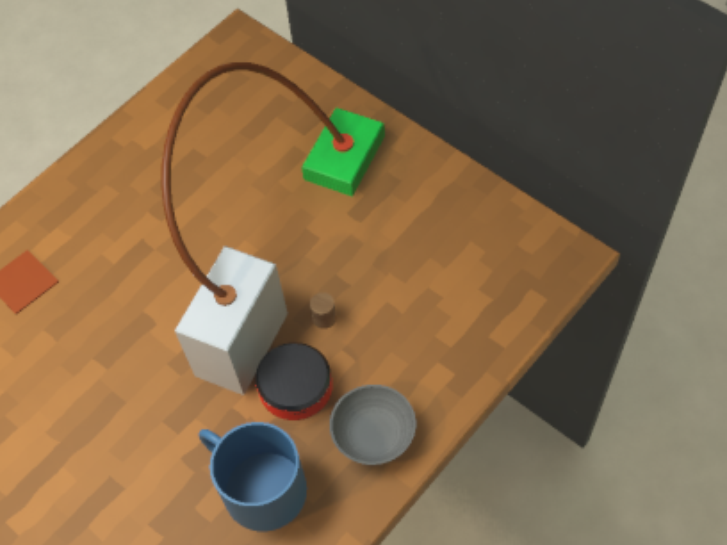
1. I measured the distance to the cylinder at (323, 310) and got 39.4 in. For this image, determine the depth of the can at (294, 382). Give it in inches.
38 in
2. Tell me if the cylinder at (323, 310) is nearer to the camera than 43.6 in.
yep
